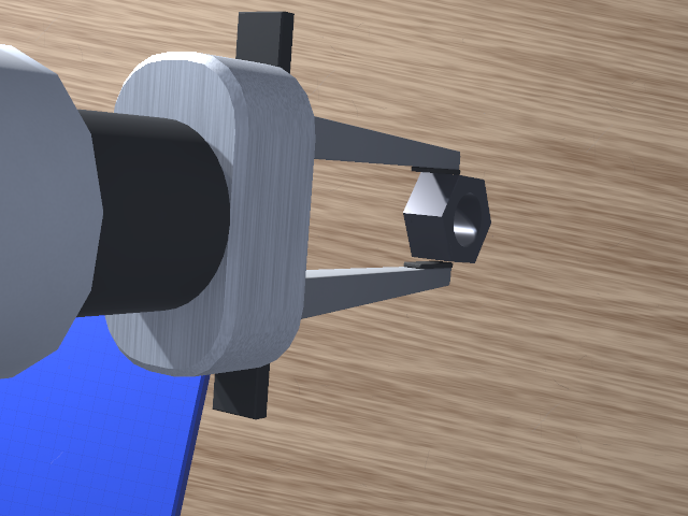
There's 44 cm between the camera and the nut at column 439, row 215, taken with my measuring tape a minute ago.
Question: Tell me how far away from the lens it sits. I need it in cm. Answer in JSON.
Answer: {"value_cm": 44}

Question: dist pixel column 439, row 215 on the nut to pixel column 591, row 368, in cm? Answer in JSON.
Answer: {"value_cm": 96.1}

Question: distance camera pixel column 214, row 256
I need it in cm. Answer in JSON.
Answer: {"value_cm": 31.8}

